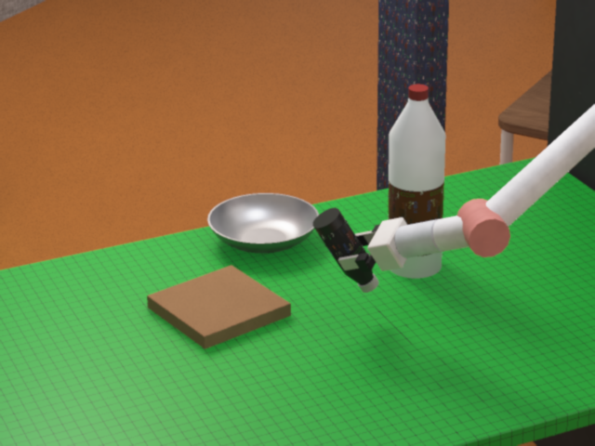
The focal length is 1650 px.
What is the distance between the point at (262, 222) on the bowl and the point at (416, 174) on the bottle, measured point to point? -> 0.36 m
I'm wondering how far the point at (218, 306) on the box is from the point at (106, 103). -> 2.53 m
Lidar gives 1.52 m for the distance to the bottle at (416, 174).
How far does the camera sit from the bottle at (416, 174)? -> 1.52 m
